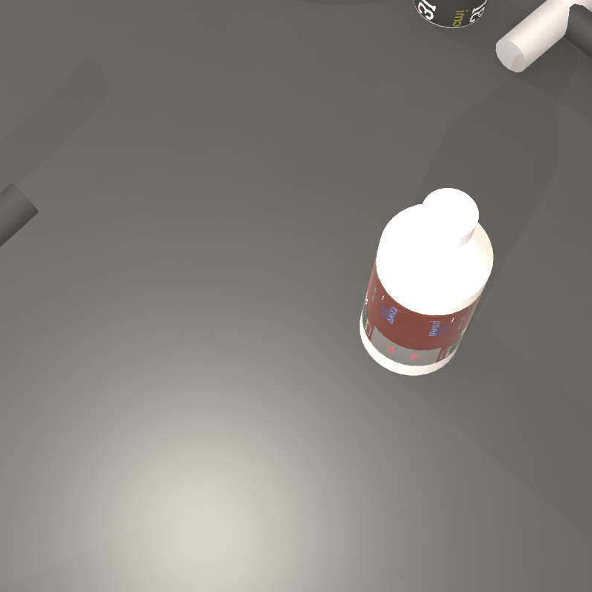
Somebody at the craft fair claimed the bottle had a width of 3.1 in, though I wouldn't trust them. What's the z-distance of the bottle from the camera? ~26.9 in.
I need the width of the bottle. ~2.4 in.
